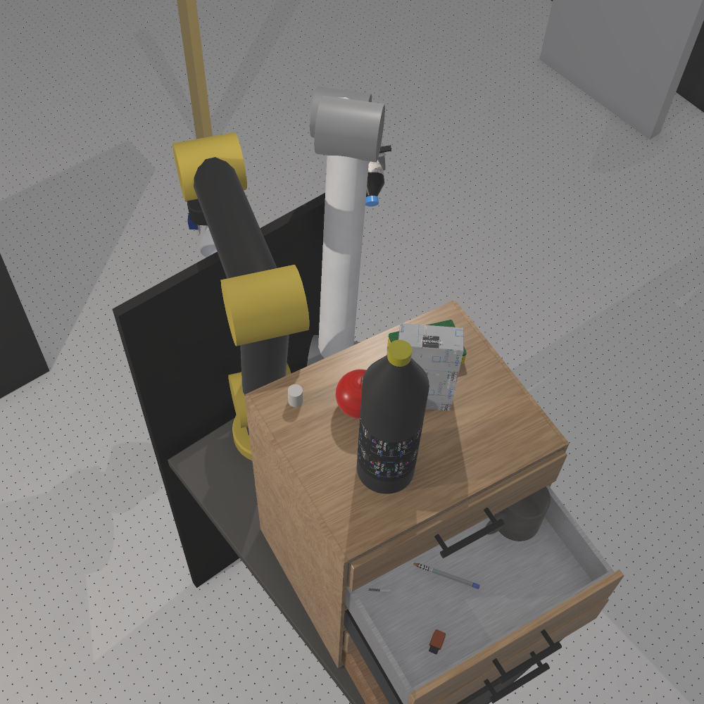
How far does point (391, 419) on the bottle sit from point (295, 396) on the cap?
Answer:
0.27 m.
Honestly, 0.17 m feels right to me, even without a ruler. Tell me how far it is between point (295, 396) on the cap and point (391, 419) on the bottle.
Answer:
0.27 m.
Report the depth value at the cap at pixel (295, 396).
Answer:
1.46 m.
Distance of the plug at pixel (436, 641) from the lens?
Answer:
1.46 m.
